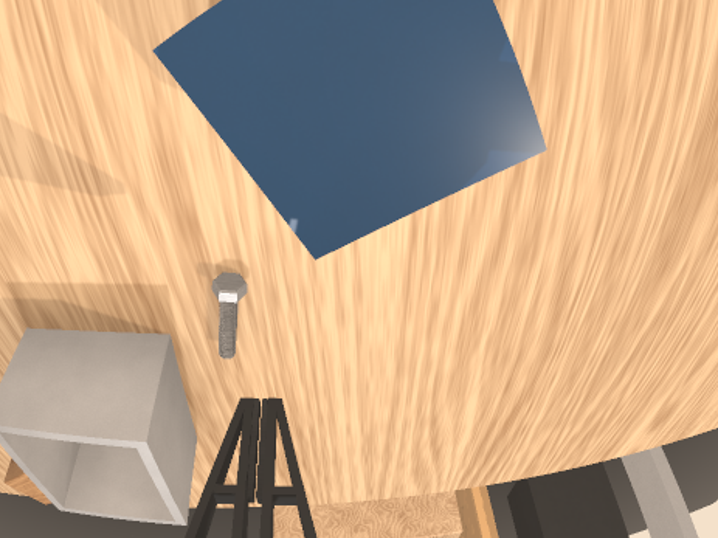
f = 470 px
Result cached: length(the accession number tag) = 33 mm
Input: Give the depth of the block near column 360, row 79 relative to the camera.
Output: 85 mm
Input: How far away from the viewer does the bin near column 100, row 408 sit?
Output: 167 mm
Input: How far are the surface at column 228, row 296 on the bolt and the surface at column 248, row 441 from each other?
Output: 76 mm
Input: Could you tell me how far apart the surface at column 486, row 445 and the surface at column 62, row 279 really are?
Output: 280 mm
